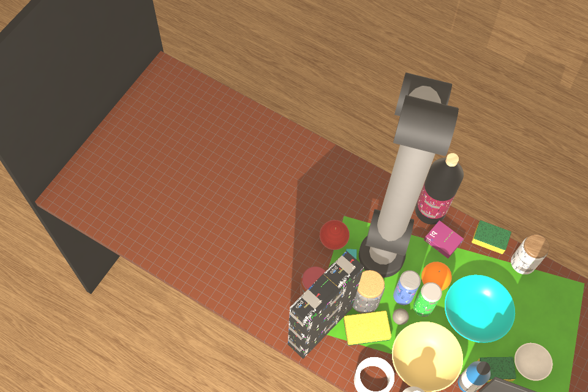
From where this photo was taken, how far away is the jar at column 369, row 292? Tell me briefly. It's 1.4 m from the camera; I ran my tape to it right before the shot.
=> 1.4 m.
